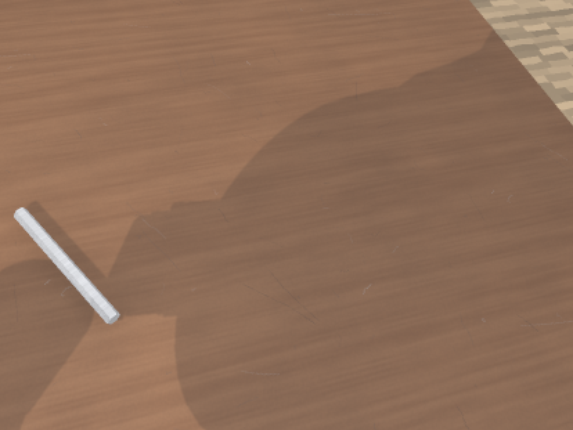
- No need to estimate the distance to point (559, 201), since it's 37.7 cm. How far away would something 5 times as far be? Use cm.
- That would be 188.5 cm.
